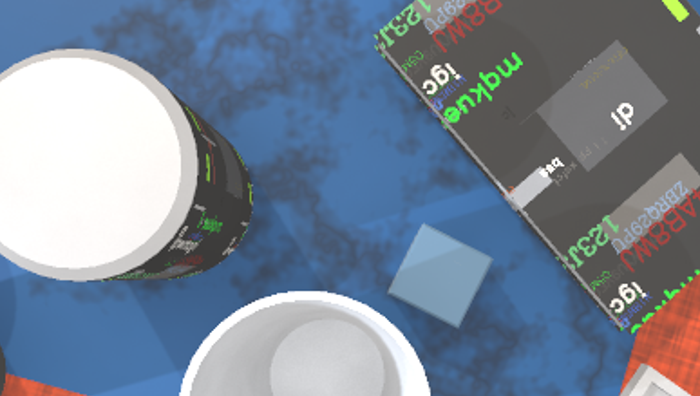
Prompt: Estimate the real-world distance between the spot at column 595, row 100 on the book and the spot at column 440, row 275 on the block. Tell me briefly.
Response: 11.1 cm

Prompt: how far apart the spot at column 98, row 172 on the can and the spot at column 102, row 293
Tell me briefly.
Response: Straight line: 12.4 cm.

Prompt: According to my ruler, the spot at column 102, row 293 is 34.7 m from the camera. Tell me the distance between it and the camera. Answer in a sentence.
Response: About 34.7 cm, going by the photo. Is 34.7 m a typo?

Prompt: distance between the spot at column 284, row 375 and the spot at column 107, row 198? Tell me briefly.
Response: Roughly 13.4 cm in a straight line.

